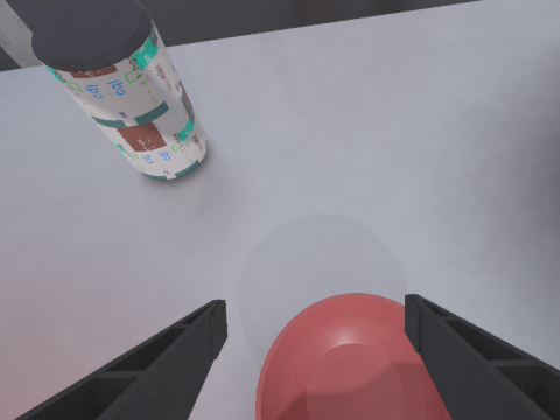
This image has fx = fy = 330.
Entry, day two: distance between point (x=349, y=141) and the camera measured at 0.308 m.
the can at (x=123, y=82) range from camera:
0.209 m
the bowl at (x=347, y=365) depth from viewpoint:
0.223 m
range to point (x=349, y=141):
0.308 m
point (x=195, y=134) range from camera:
0.285 m
